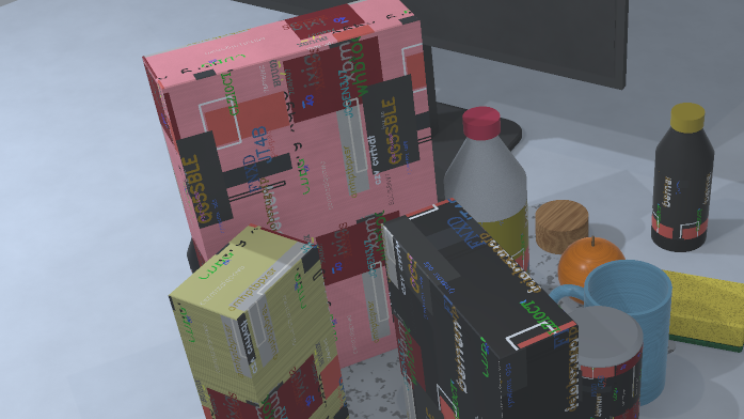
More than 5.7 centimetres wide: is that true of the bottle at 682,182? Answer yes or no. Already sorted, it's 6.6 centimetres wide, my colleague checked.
yes

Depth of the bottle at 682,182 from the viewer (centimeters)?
136.7 centimetres

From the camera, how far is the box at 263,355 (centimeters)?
106.1 centimetres

